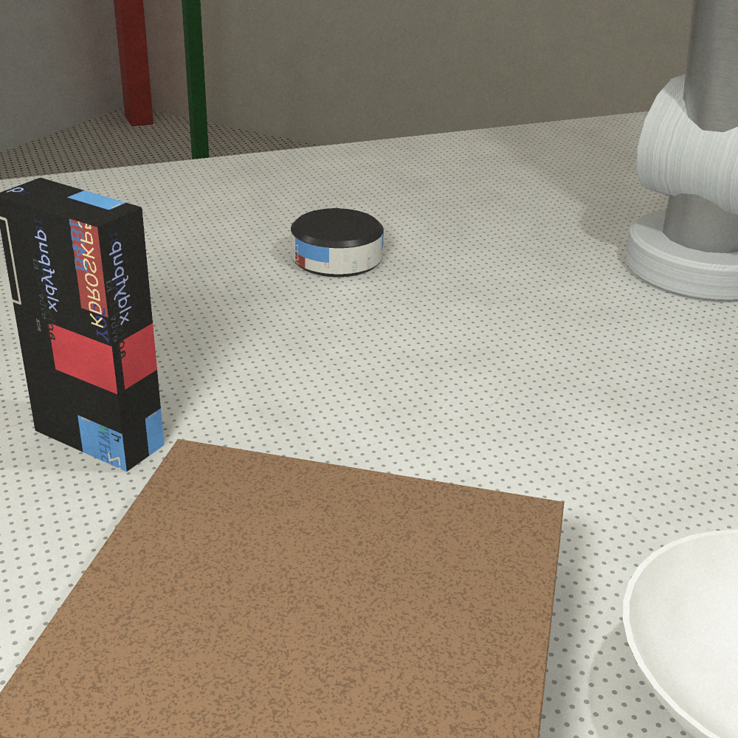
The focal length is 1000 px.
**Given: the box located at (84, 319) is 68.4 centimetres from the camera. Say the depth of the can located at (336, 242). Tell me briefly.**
The camera is 100.7 centimetres from the can located at (336, 242).

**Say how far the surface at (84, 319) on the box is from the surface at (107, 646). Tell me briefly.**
It comes to 24.8 centimetres.

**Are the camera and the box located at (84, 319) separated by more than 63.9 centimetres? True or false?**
True

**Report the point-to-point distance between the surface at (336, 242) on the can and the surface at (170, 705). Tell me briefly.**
I get 59.6 centimetres.

